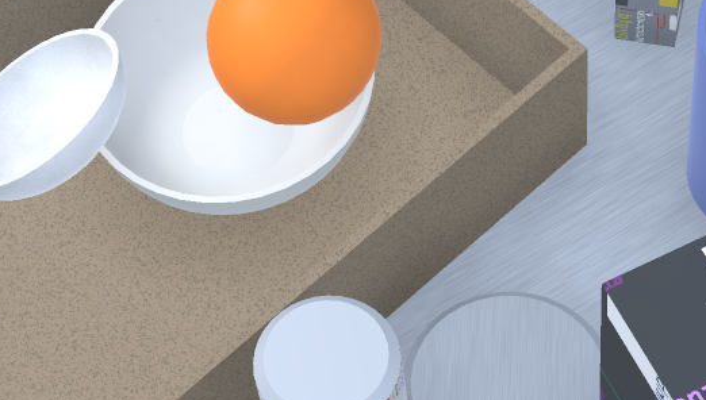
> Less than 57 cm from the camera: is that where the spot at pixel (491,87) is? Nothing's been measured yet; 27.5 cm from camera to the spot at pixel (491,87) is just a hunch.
no
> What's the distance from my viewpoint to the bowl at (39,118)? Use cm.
104.2 cm
